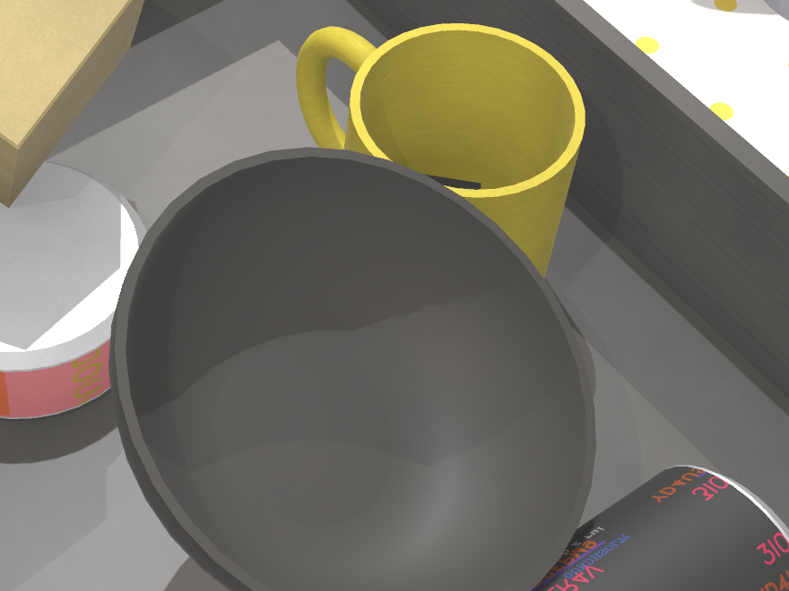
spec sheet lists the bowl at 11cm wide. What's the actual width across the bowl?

11cm

